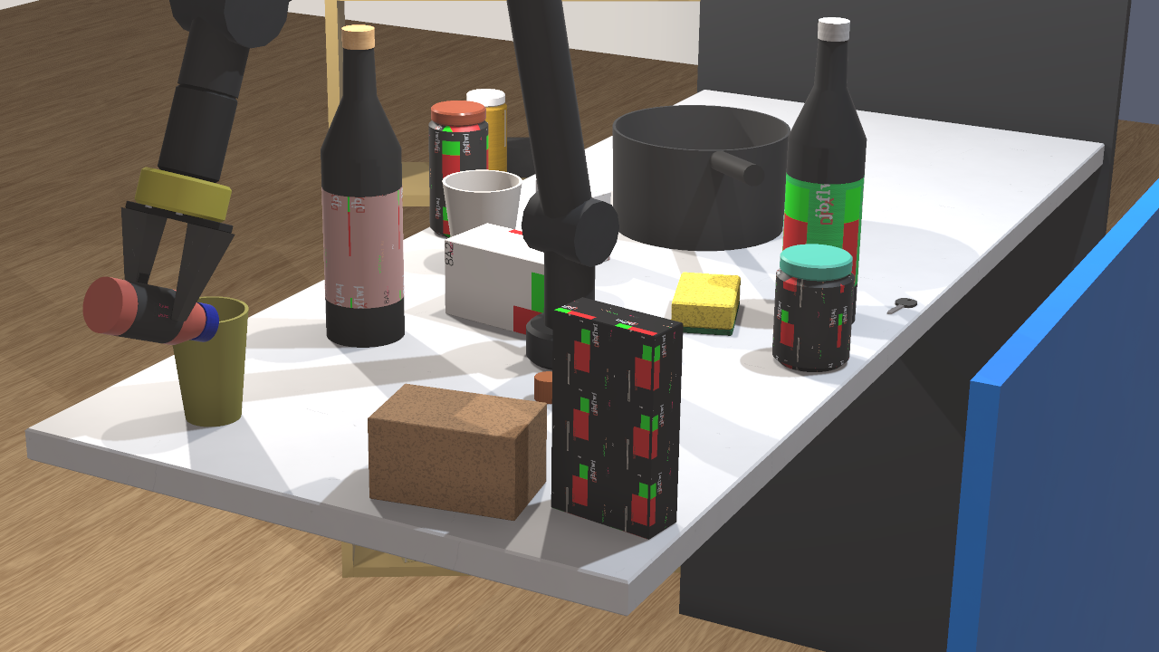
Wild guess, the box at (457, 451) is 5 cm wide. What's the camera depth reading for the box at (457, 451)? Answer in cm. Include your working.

True size ≈ 9.8 cm
Endpoints: (448, 509), (464, 392)
Apparent size = √((464 - 448)² + (509 - 392)²) = 118 px
Focal length ≈ 2020 px
Distance = focal length × true size / apparent size = 2020 × 9.8 / 118 = 167.8 cm
